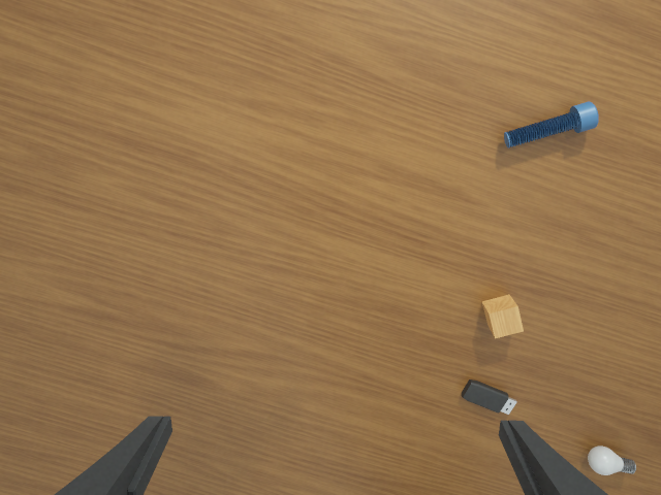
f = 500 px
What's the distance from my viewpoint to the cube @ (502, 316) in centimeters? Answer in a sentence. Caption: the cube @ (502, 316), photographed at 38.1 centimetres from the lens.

That's given as 38.1 centimetres.

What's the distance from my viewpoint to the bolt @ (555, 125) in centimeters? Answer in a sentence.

The camera is 34.3 centimetres from the bolt @ (555, 125).

